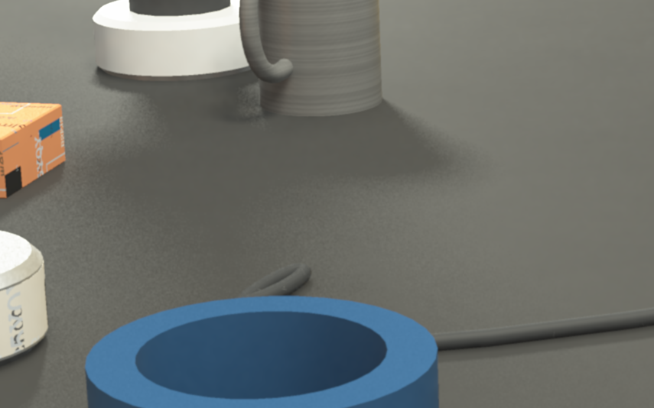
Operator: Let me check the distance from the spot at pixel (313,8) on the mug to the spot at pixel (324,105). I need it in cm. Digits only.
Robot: 5.4
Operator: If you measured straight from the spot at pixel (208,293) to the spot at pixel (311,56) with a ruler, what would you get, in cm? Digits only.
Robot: 29.9
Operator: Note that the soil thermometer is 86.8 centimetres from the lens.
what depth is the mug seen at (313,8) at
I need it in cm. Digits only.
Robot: 109.6
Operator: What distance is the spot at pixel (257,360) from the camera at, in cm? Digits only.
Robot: 66.4
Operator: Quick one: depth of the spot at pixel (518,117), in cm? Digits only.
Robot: 109.3
